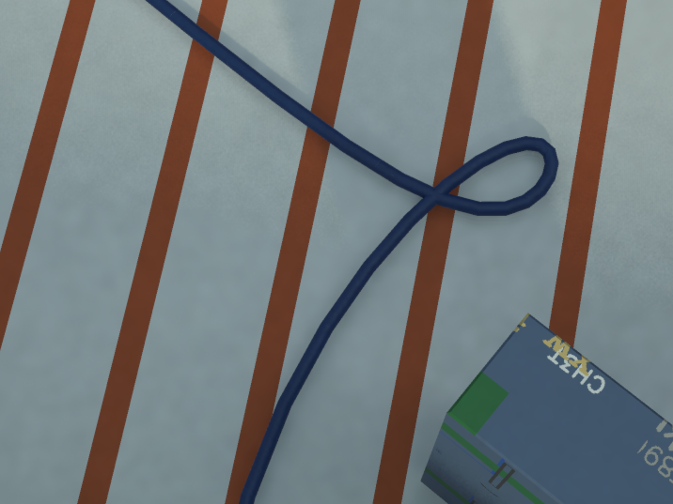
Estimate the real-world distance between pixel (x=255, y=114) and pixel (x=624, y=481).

11.1 in

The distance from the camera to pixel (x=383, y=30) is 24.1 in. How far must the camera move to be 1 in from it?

23.1 in

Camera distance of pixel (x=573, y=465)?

14.9 in

